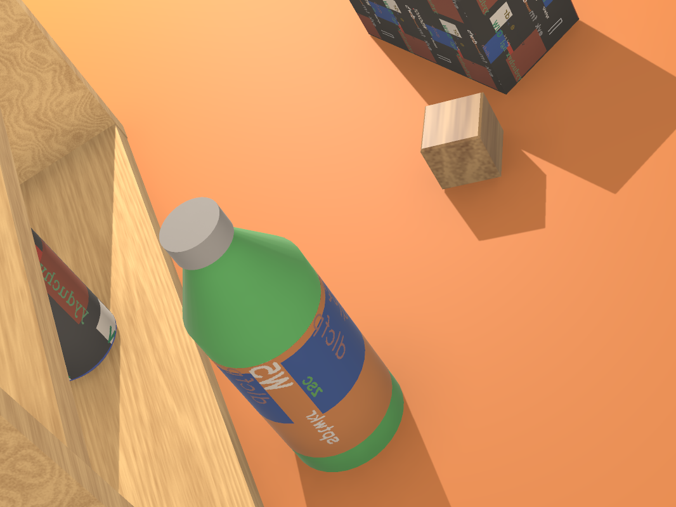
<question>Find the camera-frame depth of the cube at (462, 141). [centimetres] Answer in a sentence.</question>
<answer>The camera is separated from the cube at (462, 141) by 72.6 cm.</answer>
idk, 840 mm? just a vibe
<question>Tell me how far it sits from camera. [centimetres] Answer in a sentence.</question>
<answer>The camera is separated from the cube at (462, 141) by 72.6 cm.</answer>
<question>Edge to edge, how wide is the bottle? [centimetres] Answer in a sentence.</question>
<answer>In reality, the bottle is 6.2 cm wide.</answer>
